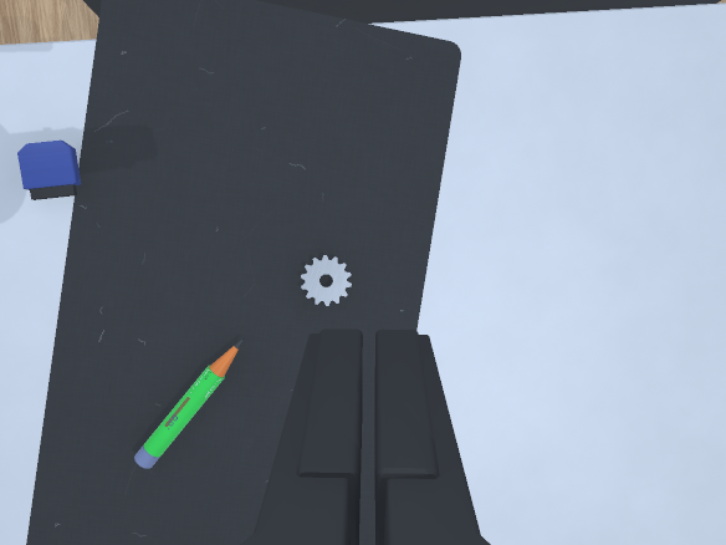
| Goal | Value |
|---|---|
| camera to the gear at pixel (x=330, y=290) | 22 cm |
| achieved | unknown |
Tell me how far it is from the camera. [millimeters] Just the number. 394
